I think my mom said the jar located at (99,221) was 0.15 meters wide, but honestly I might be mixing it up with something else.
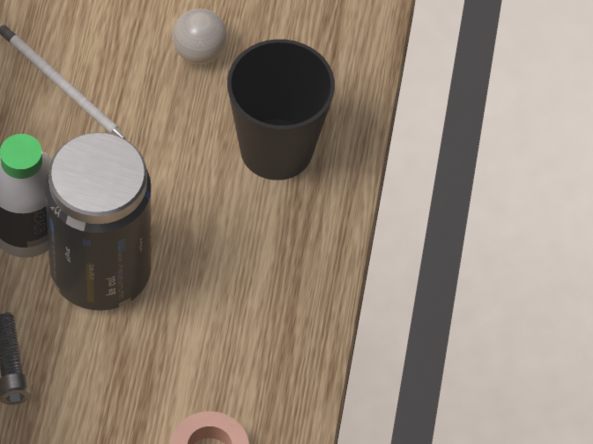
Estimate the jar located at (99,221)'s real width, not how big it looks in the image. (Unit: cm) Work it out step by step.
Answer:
Distance ≈ 207.1 cm
Edge pixels: (47, 221), (151, 221)
Size in the image = 151 - 47 = 104 px
Focal length ≈ 2930 px
Physical size = distance × size in the image / focal length = 207.1 × 104 / 2930 = 7.4 cm
